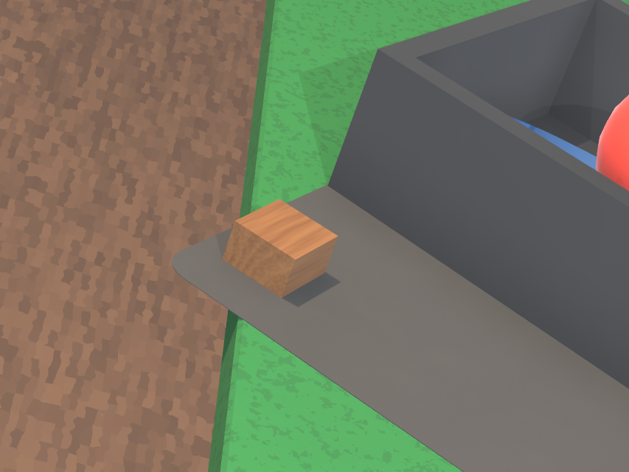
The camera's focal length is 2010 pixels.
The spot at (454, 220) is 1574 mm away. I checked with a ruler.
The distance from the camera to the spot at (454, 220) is 1574 mm.
